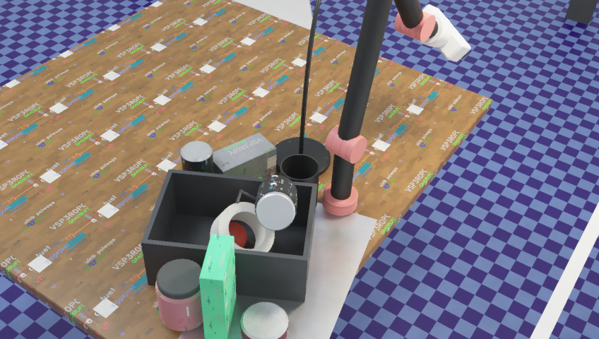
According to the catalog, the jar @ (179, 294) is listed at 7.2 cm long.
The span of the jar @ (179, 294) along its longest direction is 7.2 cm.
